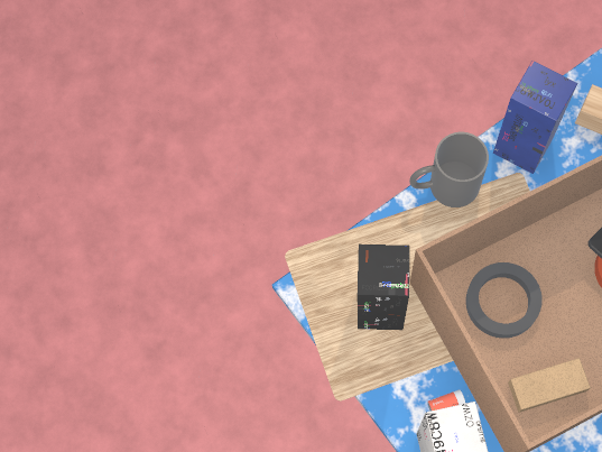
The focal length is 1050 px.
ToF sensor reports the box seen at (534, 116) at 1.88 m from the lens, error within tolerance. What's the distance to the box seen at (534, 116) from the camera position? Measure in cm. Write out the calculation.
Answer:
Distance from the camera ≈ 188.0 cm (given)
Answer: 188.0 cm
